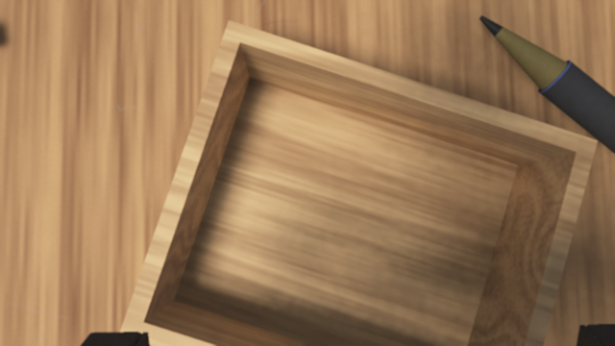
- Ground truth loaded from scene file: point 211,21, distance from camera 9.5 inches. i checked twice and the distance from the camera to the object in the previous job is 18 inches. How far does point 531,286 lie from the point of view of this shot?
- around 7.5 inches
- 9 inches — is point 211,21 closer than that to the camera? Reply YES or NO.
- NO
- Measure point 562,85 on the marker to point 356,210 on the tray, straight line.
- around 4.2 inches
